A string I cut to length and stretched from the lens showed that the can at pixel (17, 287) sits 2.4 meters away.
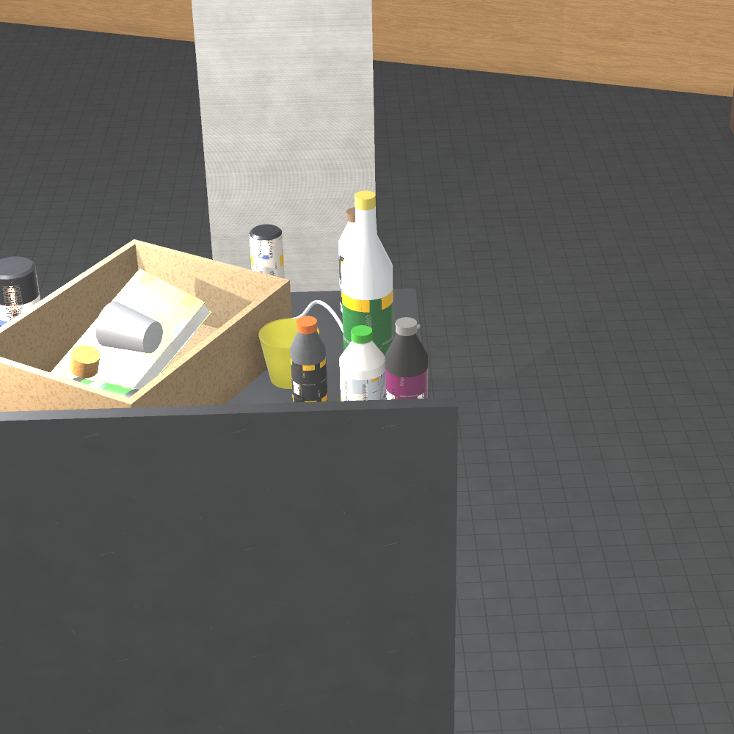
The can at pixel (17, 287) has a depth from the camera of 2.4 meters.
